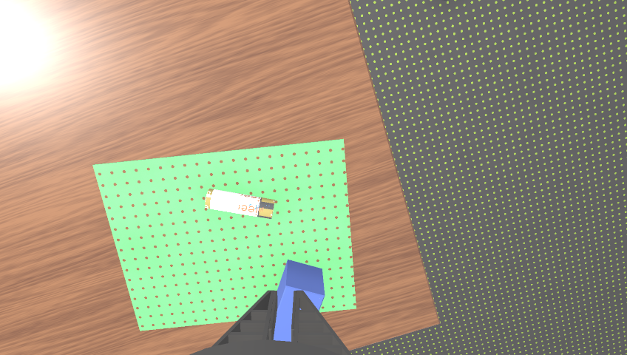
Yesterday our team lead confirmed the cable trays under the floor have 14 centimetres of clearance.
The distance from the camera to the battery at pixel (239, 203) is 39 centimetres.
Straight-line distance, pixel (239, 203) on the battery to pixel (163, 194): 8.7 centimetres.
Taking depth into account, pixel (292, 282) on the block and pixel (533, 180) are 97.1 centimetres apart.
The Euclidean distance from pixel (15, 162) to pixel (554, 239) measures 131.1 centimetres.
